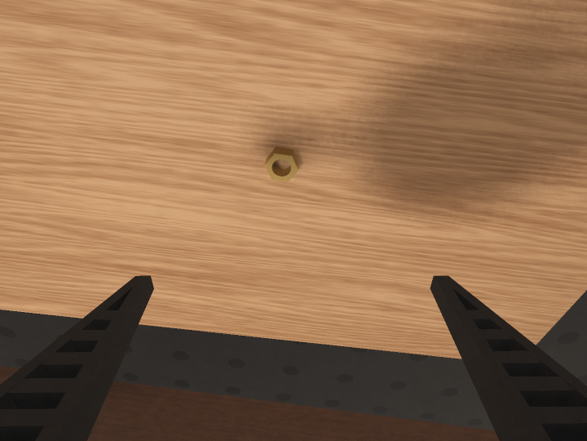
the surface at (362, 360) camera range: 31 cm
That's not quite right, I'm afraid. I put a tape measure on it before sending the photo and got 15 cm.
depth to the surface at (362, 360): 15 cm
